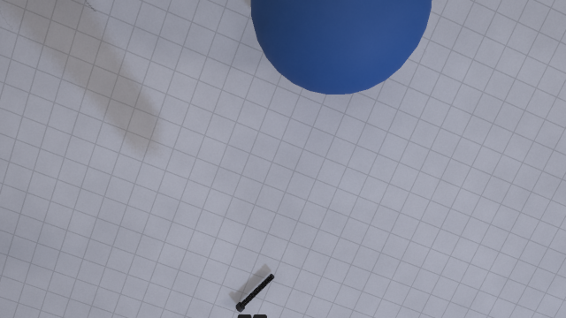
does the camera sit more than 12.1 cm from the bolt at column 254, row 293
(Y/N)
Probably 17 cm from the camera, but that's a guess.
Y
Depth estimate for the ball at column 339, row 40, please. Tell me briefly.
Roughly 11.4 cm from the viewpoint.
